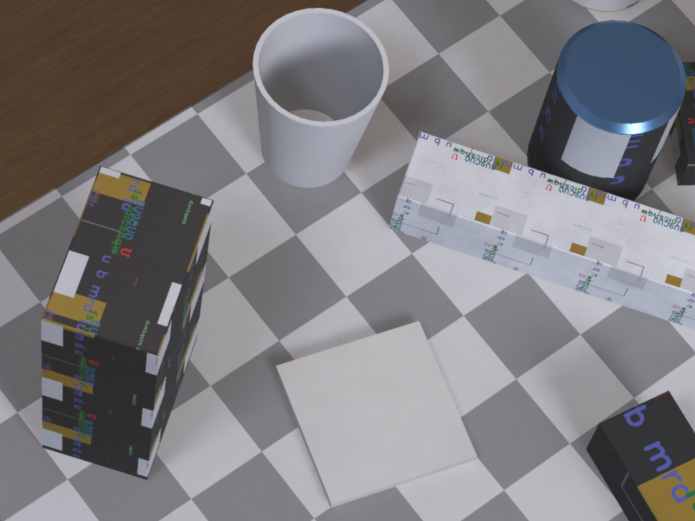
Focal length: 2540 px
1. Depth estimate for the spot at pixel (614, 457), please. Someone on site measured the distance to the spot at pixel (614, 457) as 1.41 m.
1.41 m.
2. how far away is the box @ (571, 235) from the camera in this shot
1.46 m.
